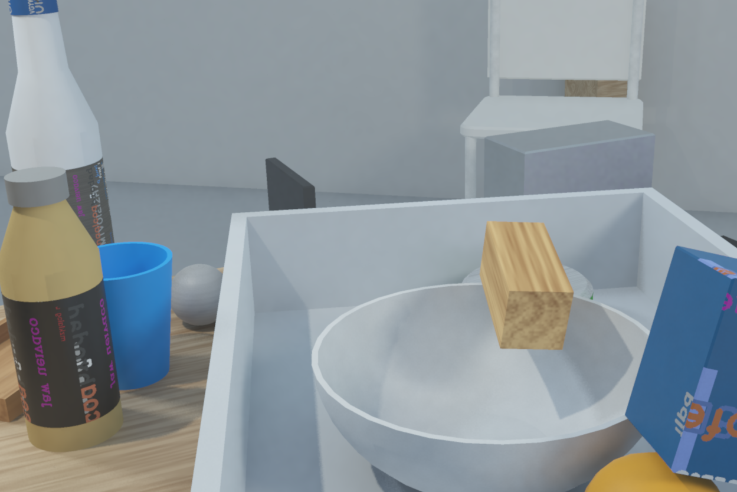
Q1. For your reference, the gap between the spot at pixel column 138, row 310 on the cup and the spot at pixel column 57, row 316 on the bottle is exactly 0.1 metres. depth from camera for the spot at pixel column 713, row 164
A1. Depth: 4.1 metres.

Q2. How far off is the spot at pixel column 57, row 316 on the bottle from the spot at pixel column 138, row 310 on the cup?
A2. Straight line: 0.1 metres.

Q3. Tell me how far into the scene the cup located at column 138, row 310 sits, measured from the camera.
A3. 0.74 metres from the camera.

